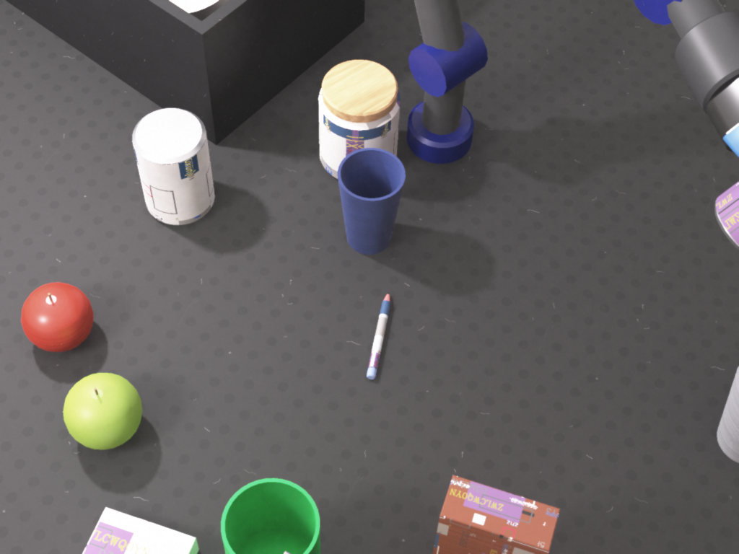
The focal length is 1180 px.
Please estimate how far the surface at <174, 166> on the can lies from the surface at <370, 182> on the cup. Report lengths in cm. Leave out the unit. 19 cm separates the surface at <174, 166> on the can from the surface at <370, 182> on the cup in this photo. 19
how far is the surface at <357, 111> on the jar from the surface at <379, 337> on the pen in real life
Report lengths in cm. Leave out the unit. 21.9
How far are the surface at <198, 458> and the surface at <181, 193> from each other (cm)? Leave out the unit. 26.2
